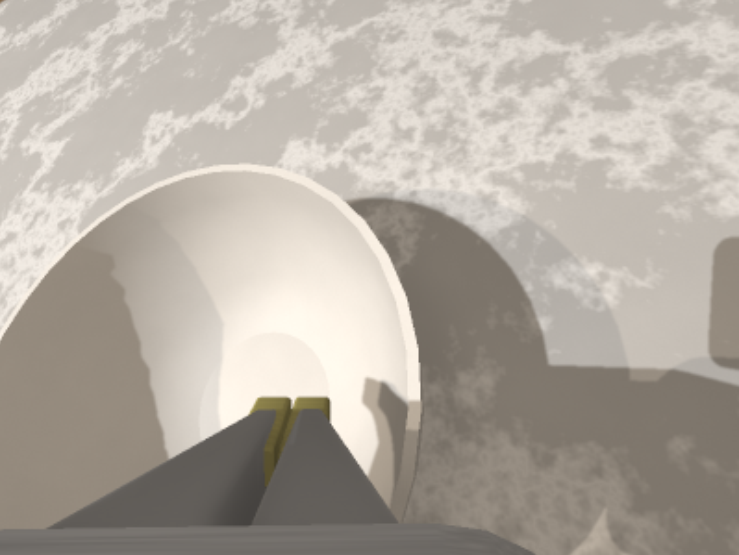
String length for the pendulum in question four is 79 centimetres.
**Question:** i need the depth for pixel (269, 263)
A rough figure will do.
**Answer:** I'd say 18 centimetres.

